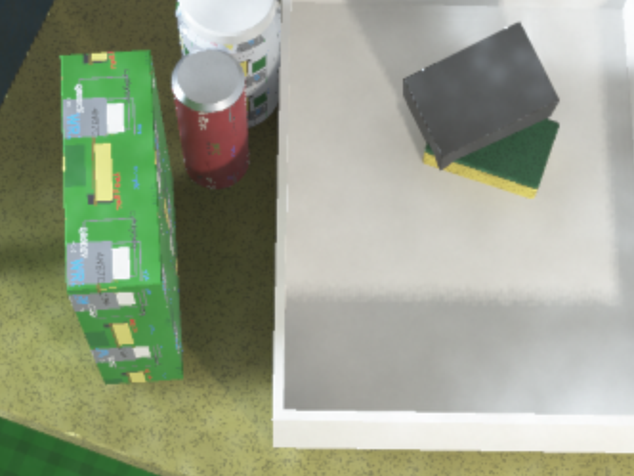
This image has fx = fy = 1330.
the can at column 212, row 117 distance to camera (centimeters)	98
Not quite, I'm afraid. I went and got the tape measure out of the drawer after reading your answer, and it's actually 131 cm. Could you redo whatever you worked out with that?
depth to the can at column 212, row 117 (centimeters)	131
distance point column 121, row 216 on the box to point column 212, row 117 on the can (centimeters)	19
